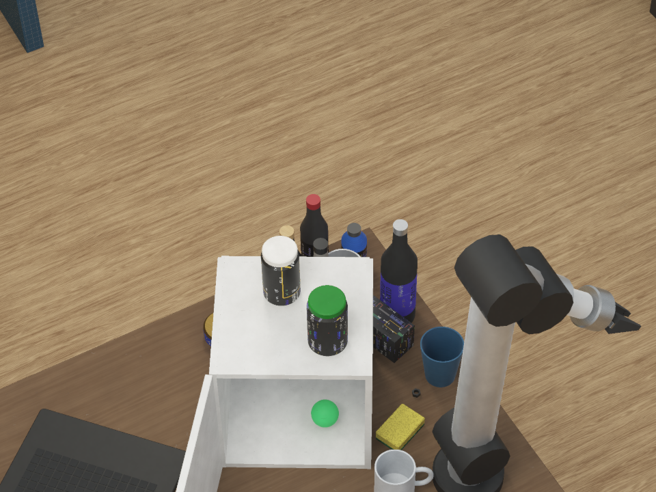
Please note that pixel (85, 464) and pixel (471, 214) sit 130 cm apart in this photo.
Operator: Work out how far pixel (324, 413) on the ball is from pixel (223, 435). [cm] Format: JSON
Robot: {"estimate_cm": 17}
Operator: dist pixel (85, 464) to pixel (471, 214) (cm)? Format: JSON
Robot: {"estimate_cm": 130}
